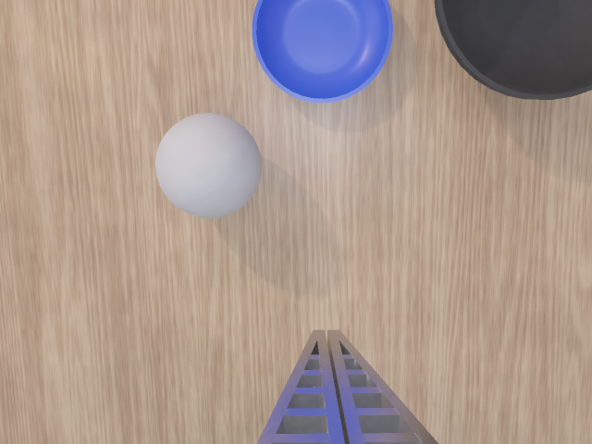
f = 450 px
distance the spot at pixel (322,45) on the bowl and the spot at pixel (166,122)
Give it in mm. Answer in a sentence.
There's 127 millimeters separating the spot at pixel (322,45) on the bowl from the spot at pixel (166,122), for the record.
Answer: The distance from the spot at pixel (322,45) on the bowl to the spot at pixel (166,122) is 127 millimeters.
